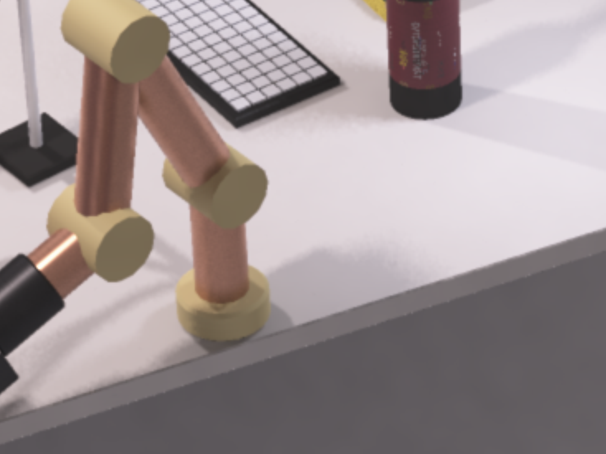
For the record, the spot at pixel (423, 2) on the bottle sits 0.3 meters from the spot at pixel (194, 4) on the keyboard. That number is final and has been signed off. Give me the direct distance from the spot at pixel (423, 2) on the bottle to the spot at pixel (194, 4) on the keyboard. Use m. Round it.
0.3
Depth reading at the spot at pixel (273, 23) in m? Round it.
4.8
